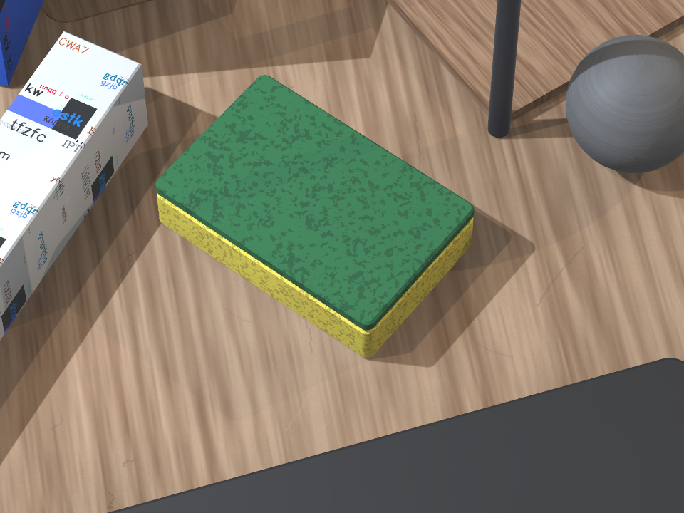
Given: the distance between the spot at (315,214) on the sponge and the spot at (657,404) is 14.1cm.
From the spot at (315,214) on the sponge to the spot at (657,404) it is 14.1cm.
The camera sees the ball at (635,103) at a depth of 98.7cm.
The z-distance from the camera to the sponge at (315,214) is 98.6cm.
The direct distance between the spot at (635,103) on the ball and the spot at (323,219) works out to 12.1cm.
